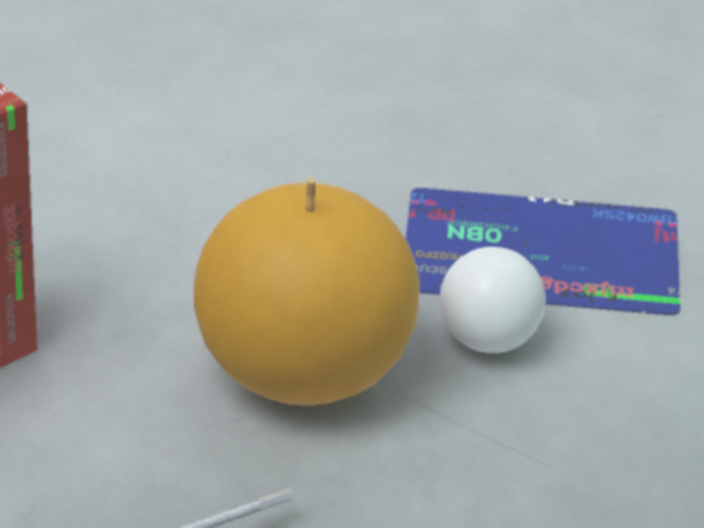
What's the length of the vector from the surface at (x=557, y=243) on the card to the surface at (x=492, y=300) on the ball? 7cm
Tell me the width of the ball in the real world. 3cm
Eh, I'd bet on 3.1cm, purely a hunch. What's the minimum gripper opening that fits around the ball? 3cm
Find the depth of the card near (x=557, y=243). 76cm
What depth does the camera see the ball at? 69.7cm
